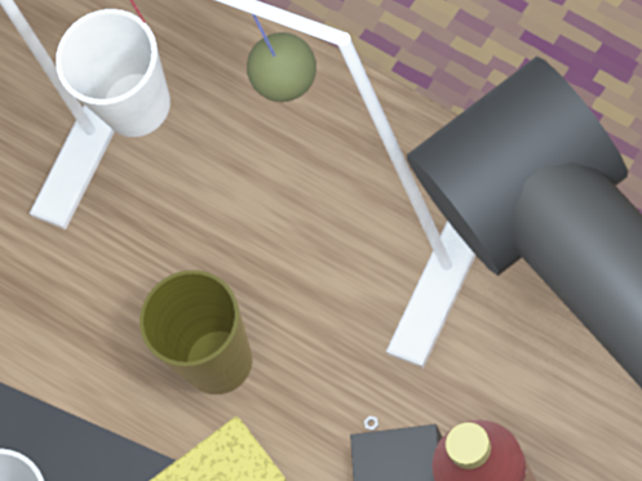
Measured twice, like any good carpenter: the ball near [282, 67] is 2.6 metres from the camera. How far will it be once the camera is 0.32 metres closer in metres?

That would be 2.28 metres.

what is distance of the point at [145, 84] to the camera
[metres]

2.65 metres from the camera.

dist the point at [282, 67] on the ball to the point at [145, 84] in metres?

Straight line: 0.11 metres.

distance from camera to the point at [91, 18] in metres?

The depth is 2.67 metres.

